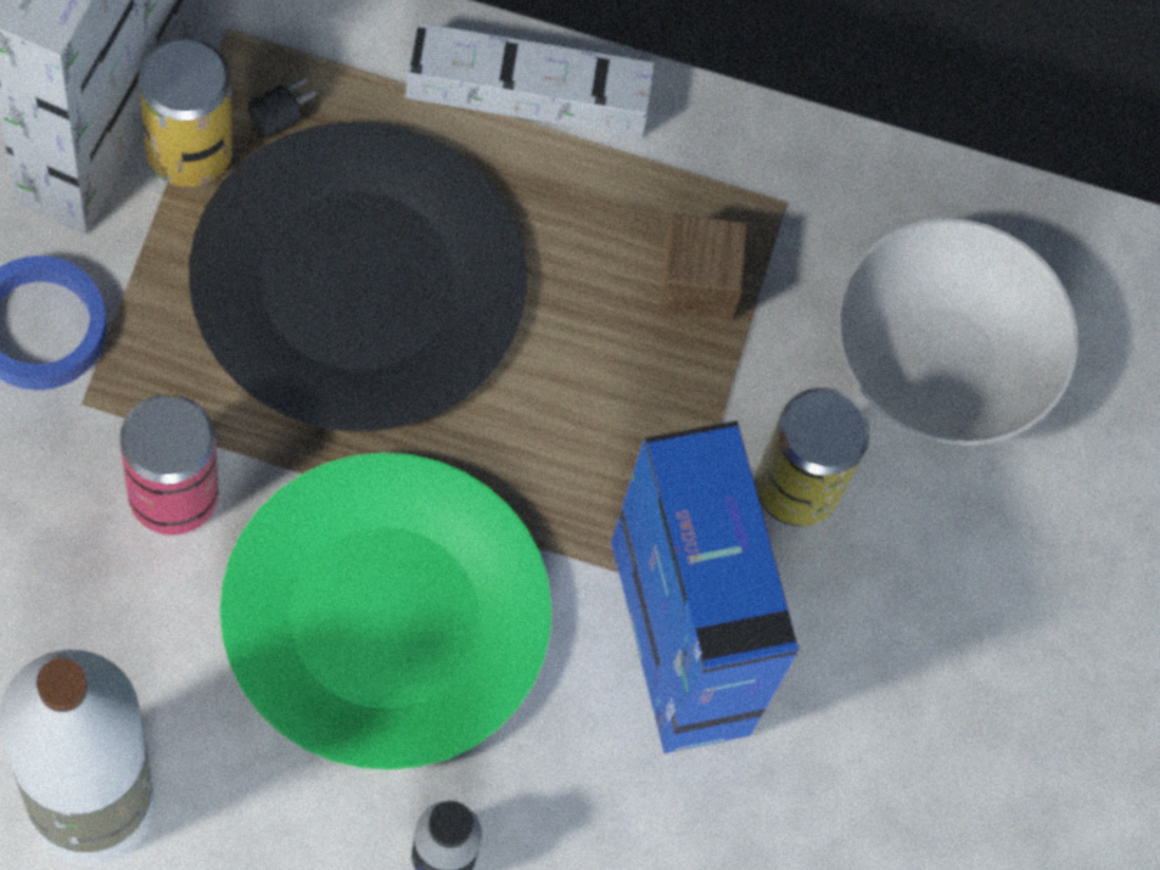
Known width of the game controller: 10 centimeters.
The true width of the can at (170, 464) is 6 centimeters.
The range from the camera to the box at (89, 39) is 204 centimeters.
